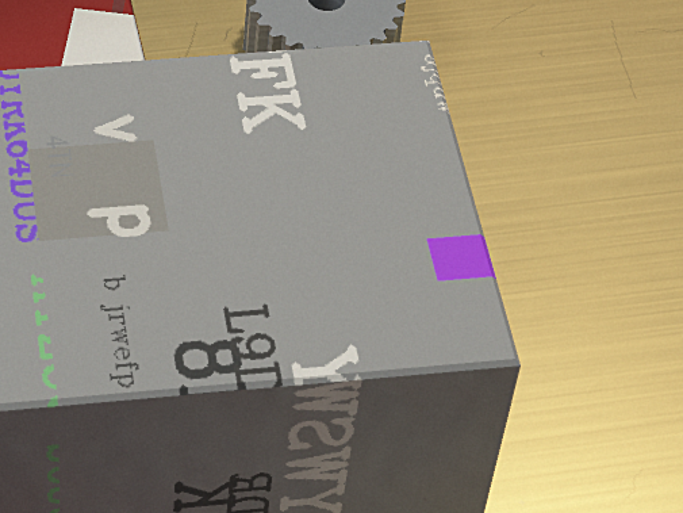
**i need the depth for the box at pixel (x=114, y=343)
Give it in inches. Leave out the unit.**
13.4

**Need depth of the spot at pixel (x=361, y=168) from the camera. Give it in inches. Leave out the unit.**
14.4

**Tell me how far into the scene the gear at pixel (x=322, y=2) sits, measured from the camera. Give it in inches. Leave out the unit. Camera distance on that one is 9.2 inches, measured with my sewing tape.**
9.2

